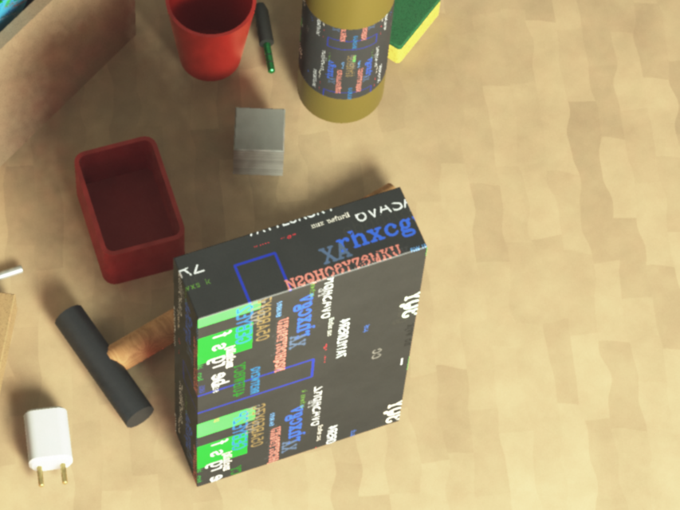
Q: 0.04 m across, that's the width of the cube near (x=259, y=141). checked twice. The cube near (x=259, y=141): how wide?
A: 0.04 m
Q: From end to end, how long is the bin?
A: around 0.11 m
